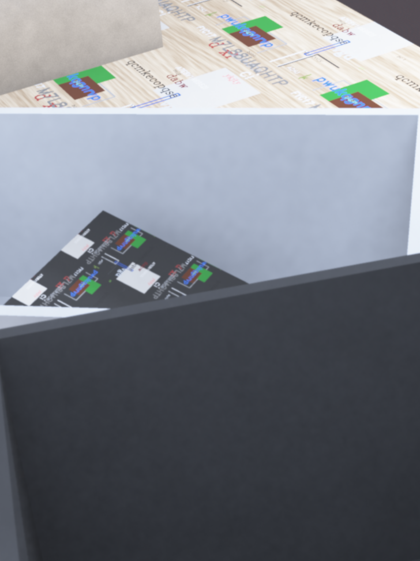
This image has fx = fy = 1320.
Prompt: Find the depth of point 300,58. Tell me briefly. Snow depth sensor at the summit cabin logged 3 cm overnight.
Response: The distance from the camera to point 300,58 is 141.7 cm.

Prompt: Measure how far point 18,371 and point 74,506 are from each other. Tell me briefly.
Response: As the crow flies, point 18,371 to point 74,506 is 9.9 cm.

